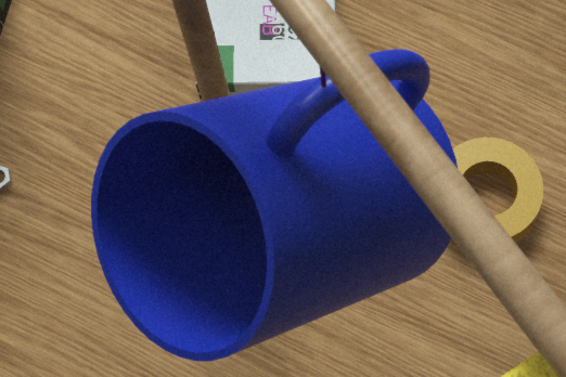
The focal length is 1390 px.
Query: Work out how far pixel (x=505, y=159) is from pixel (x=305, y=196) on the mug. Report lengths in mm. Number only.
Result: 343
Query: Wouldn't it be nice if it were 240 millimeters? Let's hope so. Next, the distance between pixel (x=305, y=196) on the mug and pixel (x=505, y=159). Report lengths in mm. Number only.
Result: 343
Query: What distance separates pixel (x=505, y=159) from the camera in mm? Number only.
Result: 759
